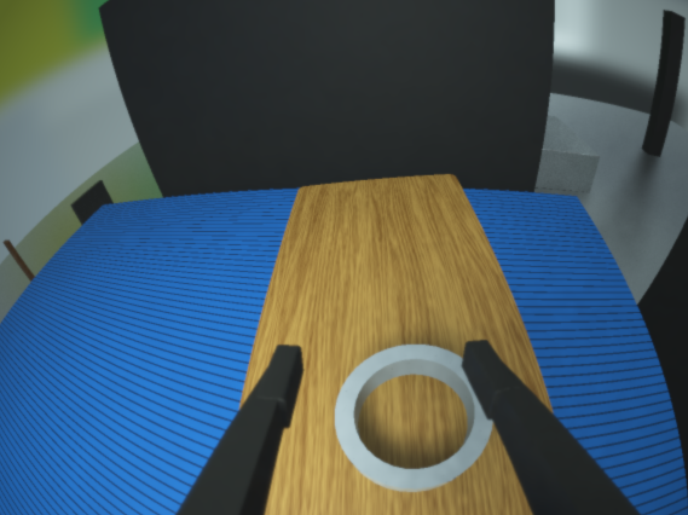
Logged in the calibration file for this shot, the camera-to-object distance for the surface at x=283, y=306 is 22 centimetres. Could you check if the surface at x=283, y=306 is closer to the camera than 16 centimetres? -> no
